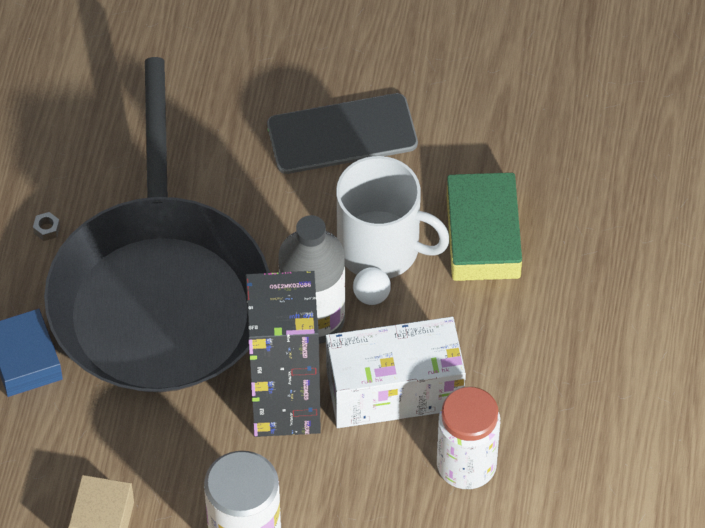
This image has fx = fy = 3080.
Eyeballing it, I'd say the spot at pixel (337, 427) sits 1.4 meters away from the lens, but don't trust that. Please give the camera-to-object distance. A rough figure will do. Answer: around 3.2 meters
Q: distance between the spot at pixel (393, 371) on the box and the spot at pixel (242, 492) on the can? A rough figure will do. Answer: around 0.2 meters
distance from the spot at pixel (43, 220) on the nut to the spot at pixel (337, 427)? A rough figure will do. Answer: around 0.4 meters
